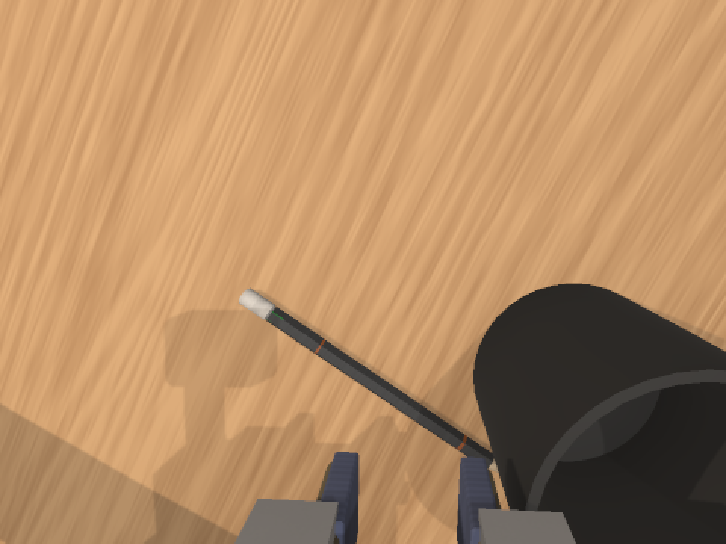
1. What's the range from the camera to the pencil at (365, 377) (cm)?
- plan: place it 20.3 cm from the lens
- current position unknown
21.6 cm.
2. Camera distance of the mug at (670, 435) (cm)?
19.3 cm.
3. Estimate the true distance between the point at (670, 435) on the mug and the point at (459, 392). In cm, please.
8.6 cm.
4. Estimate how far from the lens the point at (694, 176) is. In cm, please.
19.5 cm.
